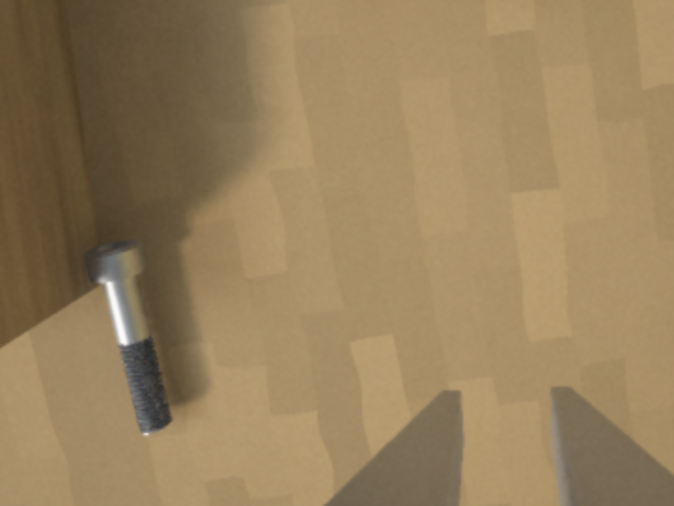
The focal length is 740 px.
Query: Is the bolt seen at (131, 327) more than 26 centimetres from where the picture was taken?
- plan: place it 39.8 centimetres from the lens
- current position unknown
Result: Nope
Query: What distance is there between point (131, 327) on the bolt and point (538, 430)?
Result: 10.4 centimetres
